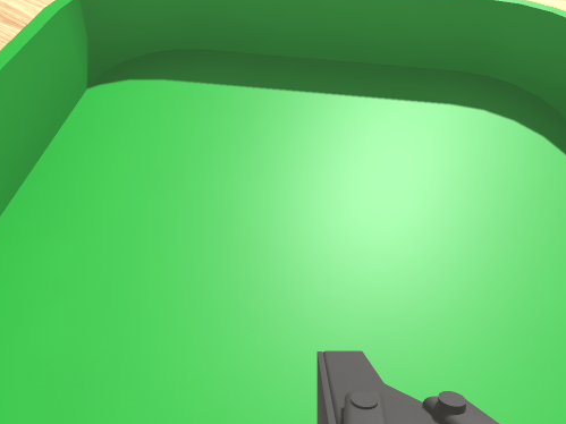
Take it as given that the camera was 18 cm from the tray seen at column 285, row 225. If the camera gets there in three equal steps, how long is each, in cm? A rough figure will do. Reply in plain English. That comes to 6 cm.
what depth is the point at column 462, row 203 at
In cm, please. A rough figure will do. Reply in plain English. That's 19 cm.
